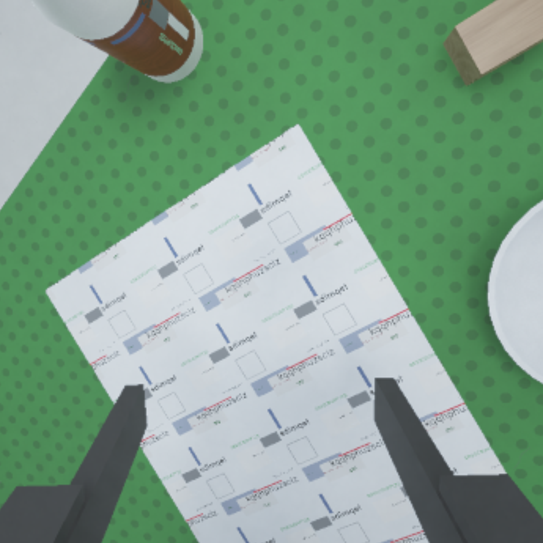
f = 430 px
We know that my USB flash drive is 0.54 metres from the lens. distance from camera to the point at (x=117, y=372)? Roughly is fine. Maybe 0.3 metres.
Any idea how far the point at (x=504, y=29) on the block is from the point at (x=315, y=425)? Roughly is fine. 0.24 metres or so.
